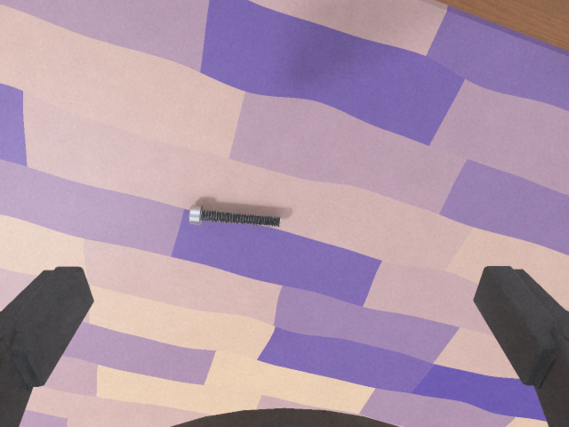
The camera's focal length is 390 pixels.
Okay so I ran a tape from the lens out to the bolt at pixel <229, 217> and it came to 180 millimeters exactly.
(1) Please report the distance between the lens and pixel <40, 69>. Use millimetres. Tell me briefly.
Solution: The distance between the lens and pixel <40, 69> is 154 millimetres.
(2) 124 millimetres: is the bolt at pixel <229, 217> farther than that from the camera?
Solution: yes
